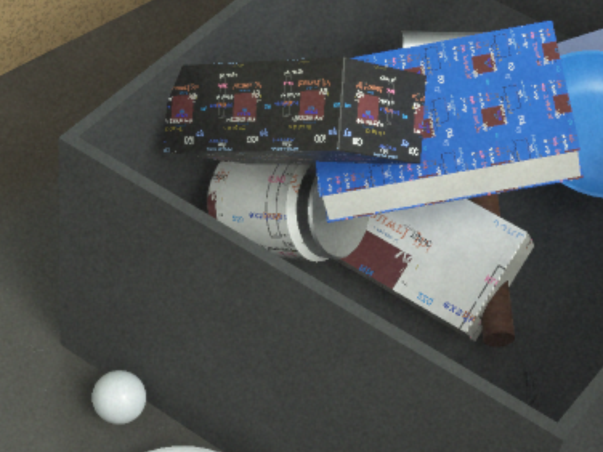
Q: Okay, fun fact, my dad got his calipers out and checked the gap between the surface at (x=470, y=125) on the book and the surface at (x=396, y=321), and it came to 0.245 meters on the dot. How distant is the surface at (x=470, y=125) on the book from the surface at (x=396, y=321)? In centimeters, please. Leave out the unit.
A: 24.5
